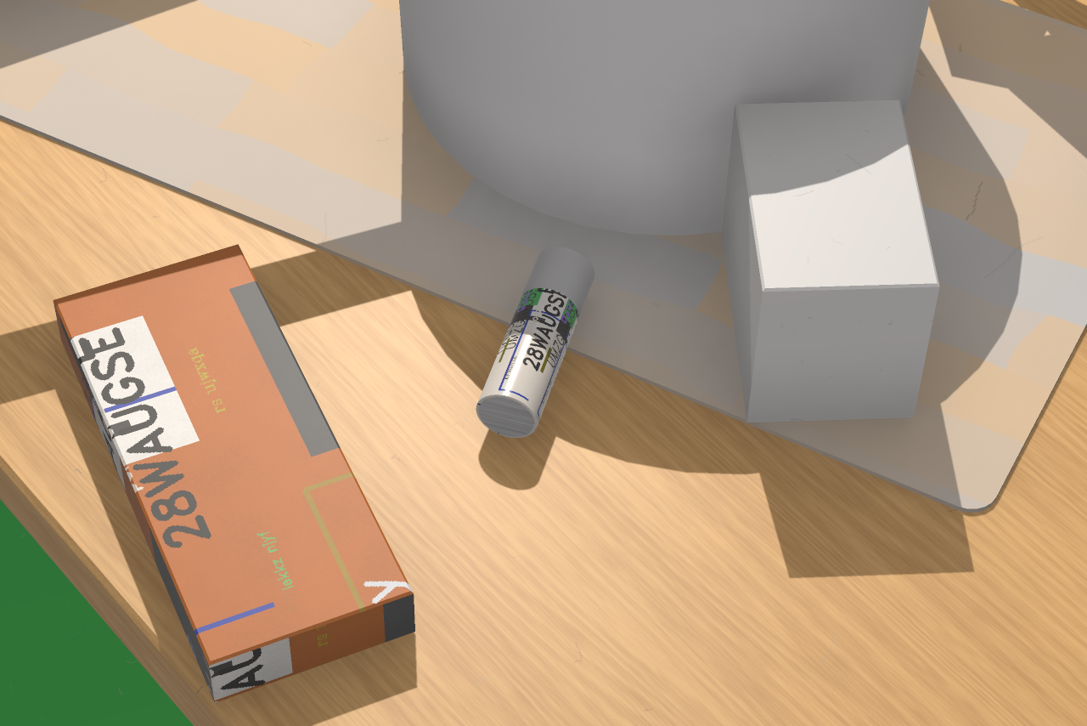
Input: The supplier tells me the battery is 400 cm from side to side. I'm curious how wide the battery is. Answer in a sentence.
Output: About 2 cm, going by the photo. Is 400 cm a typo?
